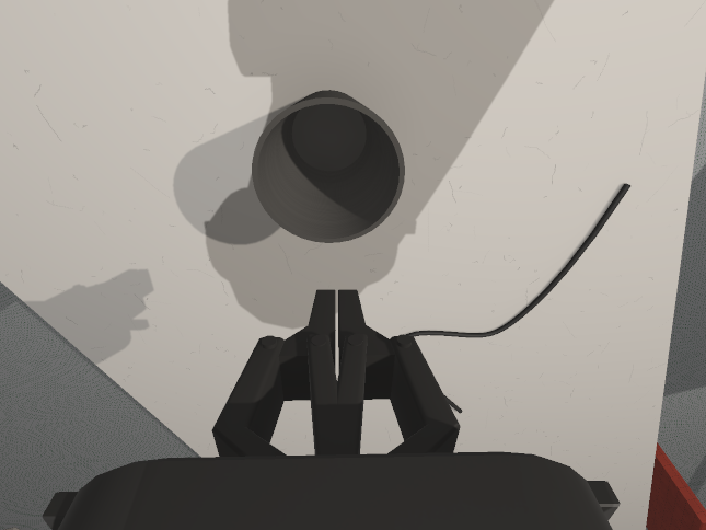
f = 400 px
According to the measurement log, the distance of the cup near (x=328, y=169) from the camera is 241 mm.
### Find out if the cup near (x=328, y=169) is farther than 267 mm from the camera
no

